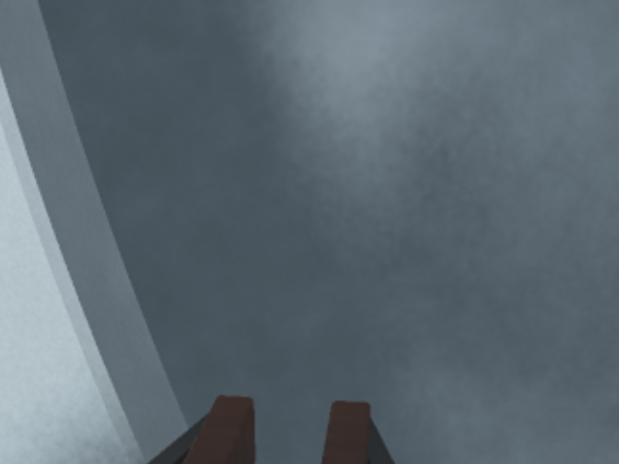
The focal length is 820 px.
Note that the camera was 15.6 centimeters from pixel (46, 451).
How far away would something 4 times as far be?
62.4 centimeters.
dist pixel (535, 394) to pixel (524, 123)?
29.6 centimeters.
